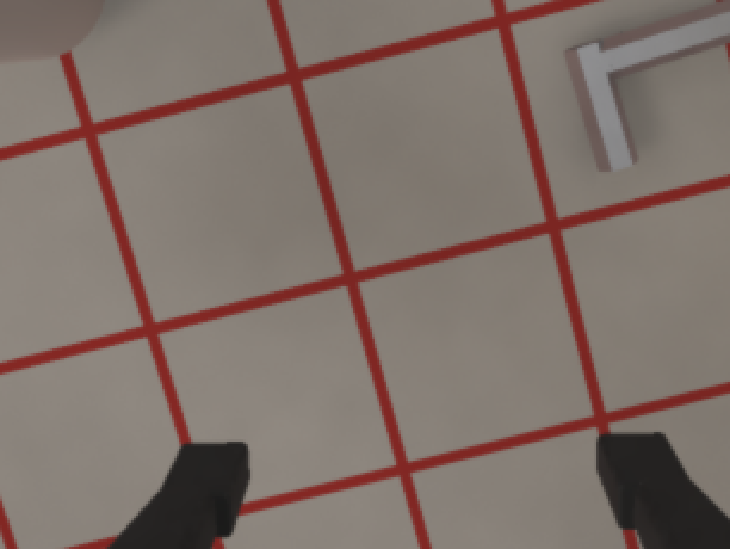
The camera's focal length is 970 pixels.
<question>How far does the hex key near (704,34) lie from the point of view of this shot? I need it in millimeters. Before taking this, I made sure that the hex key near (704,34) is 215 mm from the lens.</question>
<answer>215 mm.</answer>
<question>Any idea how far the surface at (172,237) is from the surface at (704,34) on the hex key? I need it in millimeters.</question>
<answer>135 mm.</answer>
